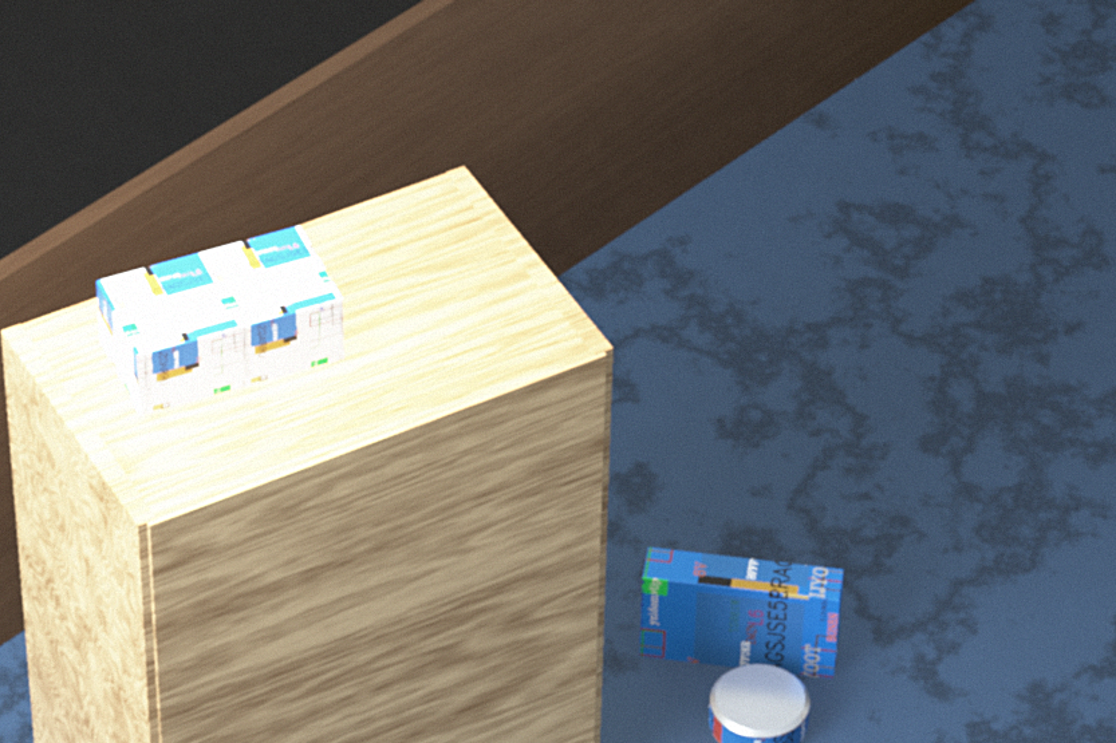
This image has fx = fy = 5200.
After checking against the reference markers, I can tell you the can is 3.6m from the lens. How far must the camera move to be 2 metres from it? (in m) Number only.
1.6
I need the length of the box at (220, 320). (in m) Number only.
0.15
